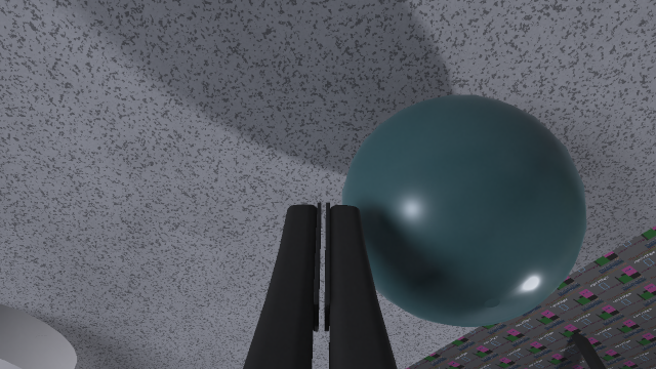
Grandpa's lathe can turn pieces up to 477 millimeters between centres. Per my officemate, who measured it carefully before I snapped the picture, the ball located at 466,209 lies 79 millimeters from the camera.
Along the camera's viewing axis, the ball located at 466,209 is 79 millimeters out.
